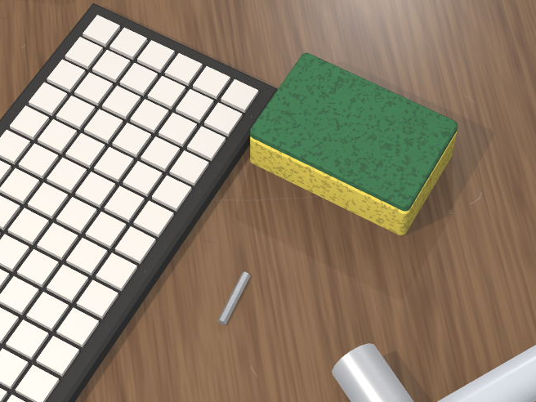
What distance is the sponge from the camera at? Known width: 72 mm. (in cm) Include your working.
Real span: about 7.2 cm (your figure)
Opposite edges: (323, 198), (378, 86)
Span in the image = sqrt((378 - 323)^2 + (198 - 86)^2) = 125 px
Focal length: about 1620 px
Depth = focal length * real span / span in the image = 1620 * 7.2 / 125 = 93.3 cm
